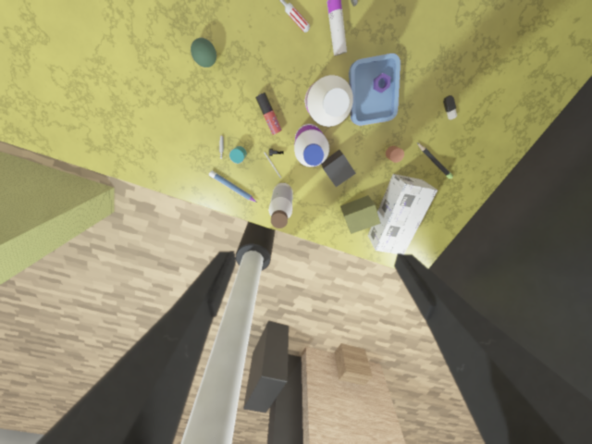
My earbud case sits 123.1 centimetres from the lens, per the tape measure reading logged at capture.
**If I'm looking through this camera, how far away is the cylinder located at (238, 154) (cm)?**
44.5

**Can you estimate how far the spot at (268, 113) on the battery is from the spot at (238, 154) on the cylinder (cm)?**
9.6

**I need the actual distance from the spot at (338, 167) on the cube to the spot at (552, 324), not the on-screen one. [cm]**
47.9

